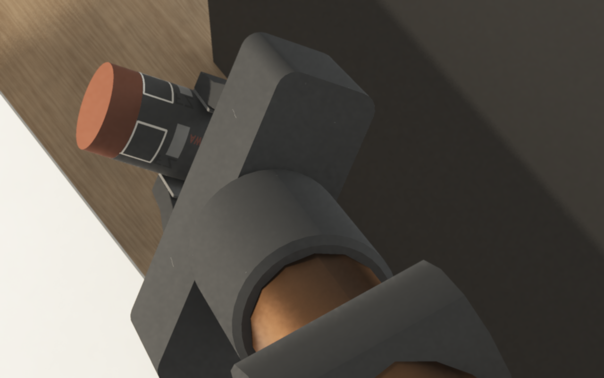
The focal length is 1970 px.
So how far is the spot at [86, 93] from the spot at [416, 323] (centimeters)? 31.9 cm
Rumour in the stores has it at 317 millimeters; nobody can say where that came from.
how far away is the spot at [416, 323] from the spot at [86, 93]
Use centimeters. 31.9 cm
